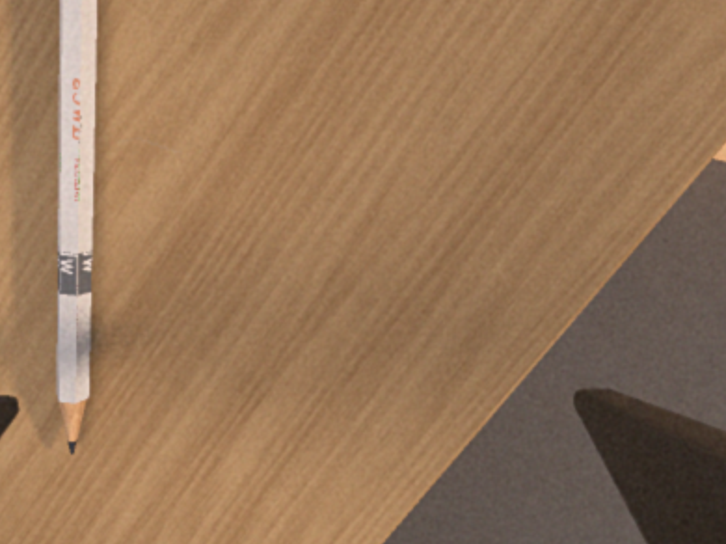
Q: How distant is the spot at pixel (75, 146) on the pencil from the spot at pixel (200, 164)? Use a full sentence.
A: The Euclidean distance from the spot at pixel (75, 146) on the pencil to the spot at pixel (200, 164) measures 2.9 centimetres.
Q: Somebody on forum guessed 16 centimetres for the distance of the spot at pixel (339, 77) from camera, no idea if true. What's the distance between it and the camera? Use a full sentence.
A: In camera coordinates, the spot at pixel (339, 77) has a depth of 16.2 centimetres.
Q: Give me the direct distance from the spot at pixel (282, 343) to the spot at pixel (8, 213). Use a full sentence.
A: The 3D distance between the spot at pixel (282, 343) and the spot at pixel (8, 213) comes to 7.7 centimetres.
